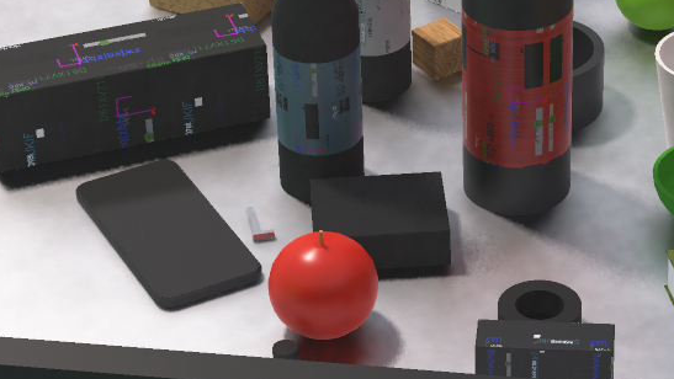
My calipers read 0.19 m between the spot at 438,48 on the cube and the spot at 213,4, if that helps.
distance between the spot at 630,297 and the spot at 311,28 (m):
0.27
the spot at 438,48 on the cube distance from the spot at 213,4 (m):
0.19
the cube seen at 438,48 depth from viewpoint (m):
1.97
